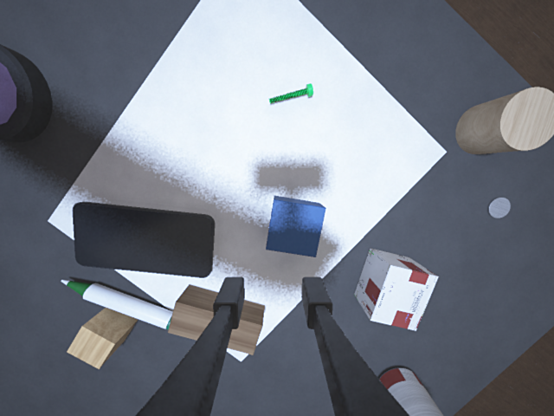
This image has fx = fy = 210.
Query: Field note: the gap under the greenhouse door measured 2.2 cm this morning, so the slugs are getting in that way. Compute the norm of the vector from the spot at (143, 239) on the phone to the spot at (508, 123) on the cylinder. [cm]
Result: 36.1 cm
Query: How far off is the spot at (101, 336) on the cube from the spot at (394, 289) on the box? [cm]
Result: 30.1 cm
